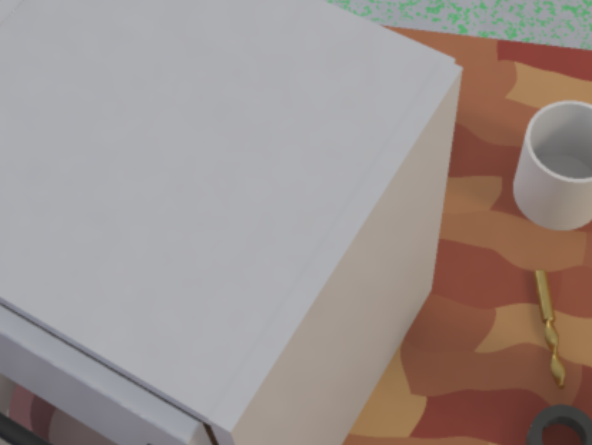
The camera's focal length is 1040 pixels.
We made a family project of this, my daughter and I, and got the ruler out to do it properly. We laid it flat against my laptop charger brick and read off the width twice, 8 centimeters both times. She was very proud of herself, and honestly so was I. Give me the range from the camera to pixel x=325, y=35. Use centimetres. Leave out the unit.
56.5
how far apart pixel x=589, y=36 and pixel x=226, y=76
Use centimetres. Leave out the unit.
159.3
